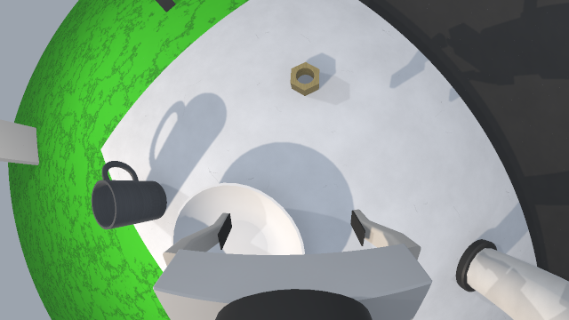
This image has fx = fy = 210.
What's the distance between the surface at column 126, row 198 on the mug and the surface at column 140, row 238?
about 104.9 centimetres

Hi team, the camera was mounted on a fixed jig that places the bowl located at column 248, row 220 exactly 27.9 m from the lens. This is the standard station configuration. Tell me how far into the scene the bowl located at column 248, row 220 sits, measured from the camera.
27.9 m can't be right. It looks like about 27.9 centimetres.

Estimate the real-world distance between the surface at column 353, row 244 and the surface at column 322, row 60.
about 26.5 centimetres

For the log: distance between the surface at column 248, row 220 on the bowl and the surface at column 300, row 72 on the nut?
about 21.8 centimetres

